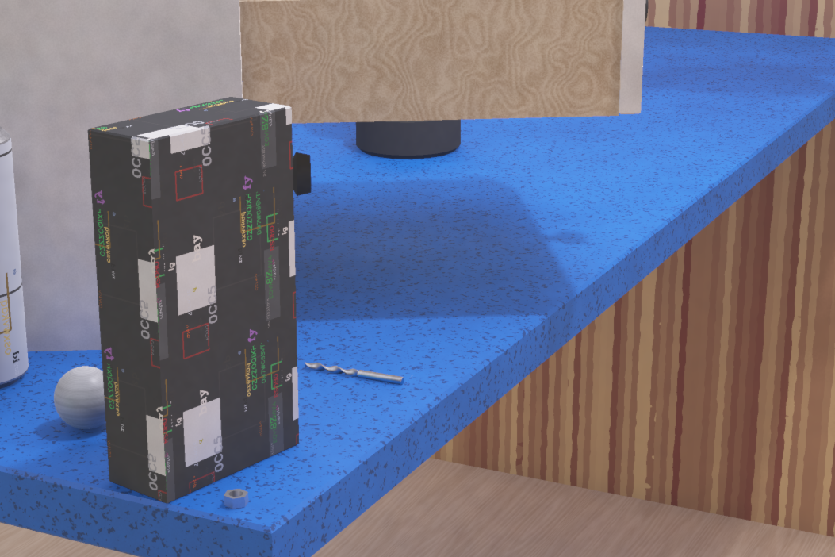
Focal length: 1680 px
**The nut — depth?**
I'd estimate 73.6 centimeters.

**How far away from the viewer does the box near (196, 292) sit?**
73 centimeters or so.

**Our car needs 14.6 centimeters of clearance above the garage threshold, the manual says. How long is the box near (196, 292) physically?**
Estimated 16.9 centimeters.

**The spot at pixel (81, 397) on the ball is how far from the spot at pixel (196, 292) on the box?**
Looks like 11.2 centimeters.

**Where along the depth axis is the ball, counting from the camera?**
I'd say 81 centimeters.

